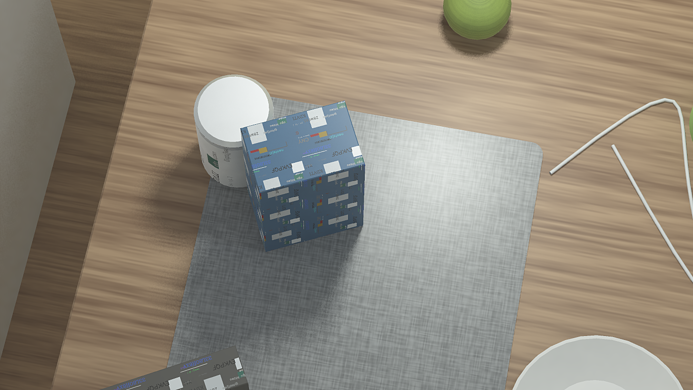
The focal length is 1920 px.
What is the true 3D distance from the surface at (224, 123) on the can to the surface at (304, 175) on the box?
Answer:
Around 0.11m.
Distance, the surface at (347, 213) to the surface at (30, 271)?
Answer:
It comes to 0.91m.
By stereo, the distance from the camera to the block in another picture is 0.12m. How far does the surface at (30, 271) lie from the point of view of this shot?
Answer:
2.6m from the camera.
